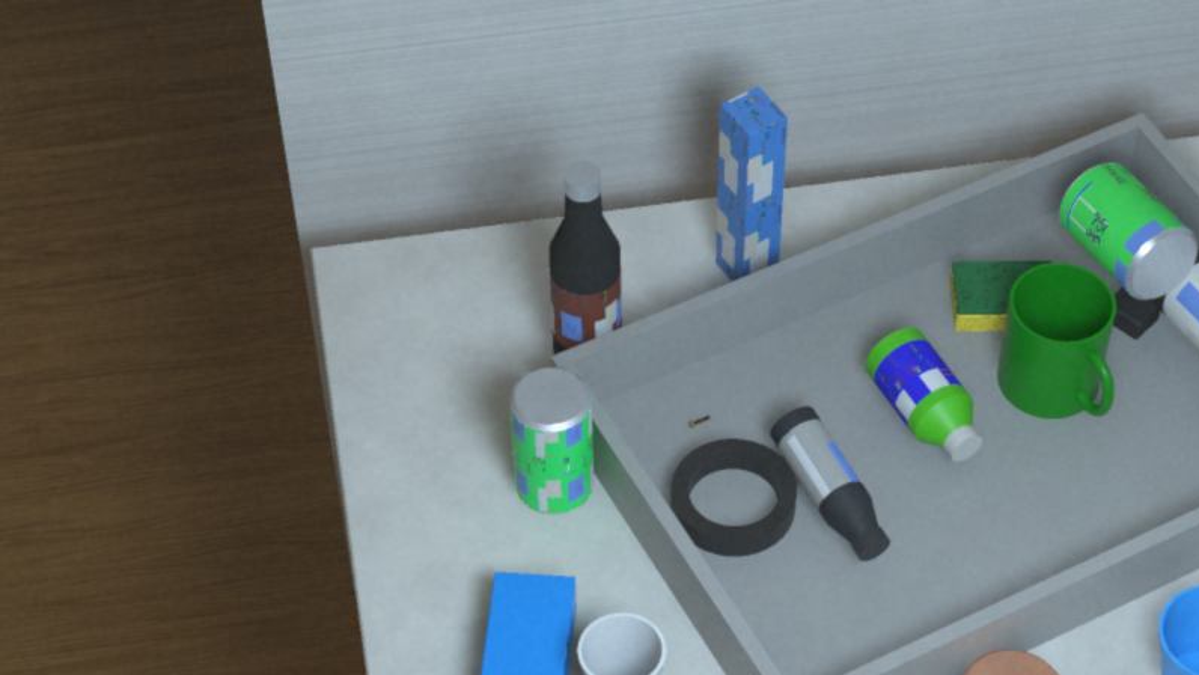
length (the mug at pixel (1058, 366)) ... 0.13 m
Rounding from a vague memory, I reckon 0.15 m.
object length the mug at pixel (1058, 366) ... 0.13 m
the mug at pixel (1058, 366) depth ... 2.28 m
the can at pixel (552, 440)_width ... 0.06 m
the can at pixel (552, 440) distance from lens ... 2.18 m
